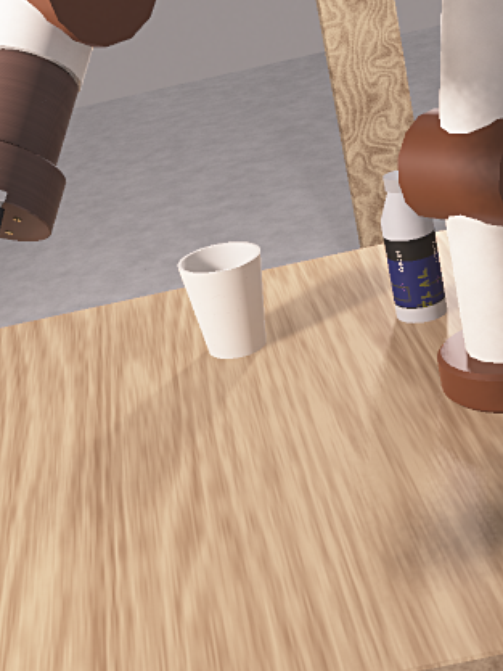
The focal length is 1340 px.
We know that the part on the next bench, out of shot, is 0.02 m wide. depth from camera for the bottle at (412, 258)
The distance between the lens and the bottle at (412, 258) is 1.29 m.

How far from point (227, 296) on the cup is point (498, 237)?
A string stretched from point (227, 296) on the cup to point (498, 237) would measure 0.3 m.

